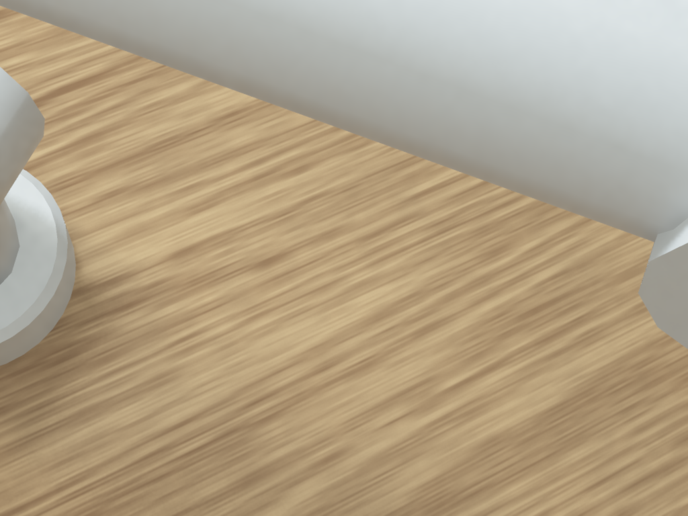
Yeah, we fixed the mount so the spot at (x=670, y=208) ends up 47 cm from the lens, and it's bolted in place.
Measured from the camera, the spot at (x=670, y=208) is 47 cm away.
